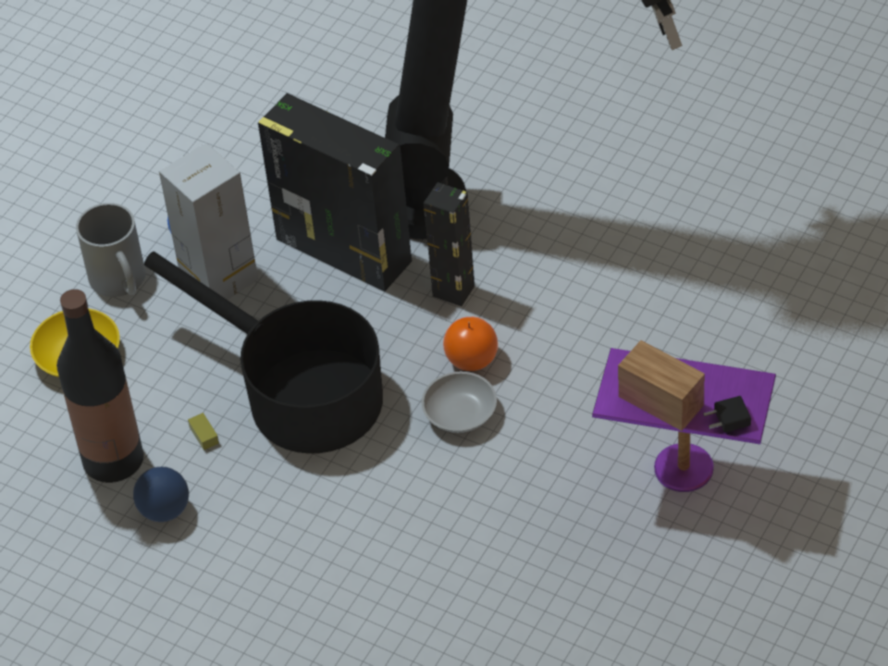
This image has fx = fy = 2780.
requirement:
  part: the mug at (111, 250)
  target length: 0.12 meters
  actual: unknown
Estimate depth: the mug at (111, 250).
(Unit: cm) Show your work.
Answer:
True span ≈ 12.0 cm
Endpoints: (100, 203), (120, 295)
Apparent span = √((120 − 100)² + (295 − 203)²) = 94 px
Distance = focal length × true span / apparent span = 2780 × 12.0 / 94 = 354.9 cm
